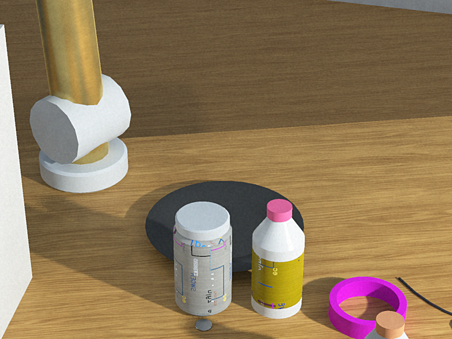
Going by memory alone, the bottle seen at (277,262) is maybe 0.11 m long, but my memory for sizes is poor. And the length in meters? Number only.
0.15
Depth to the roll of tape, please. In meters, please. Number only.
1.33
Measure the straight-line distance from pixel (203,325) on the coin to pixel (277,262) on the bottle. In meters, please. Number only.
0.12
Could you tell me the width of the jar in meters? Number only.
0.07
